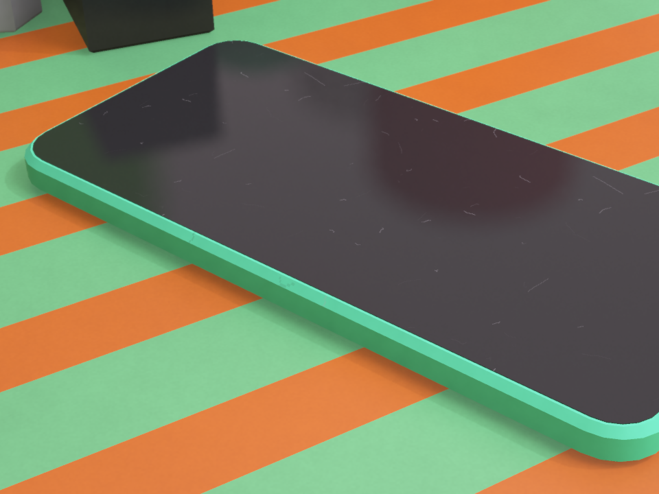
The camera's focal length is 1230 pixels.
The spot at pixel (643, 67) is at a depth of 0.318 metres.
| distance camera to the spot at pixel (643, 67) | 0.318 metres |
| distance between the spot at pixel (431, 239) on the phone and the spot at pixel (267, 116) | 0.061 metres |
